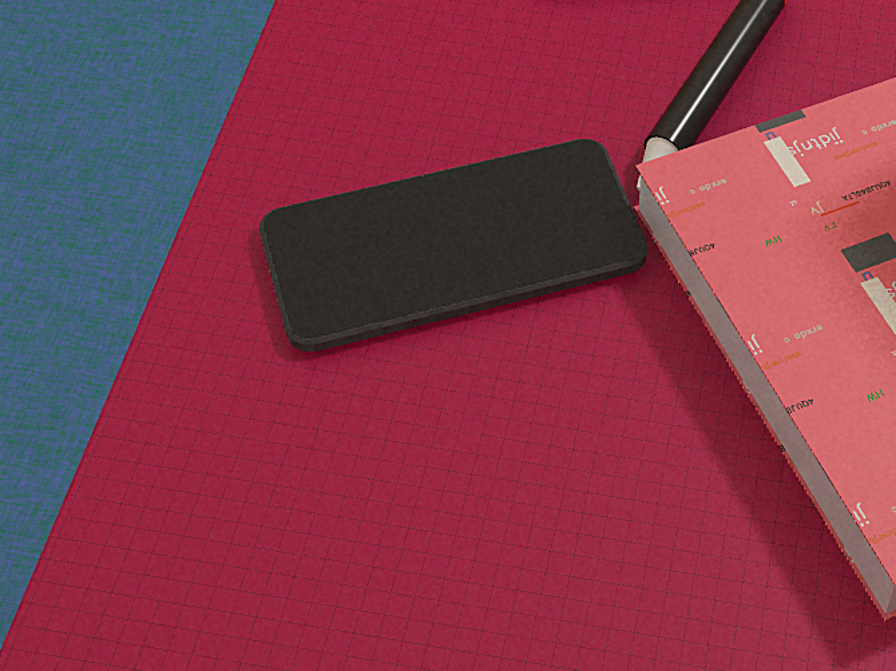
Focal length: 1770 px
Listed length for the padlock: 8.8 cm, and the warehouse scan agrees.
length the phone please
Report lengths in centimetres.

approximately 15 cm

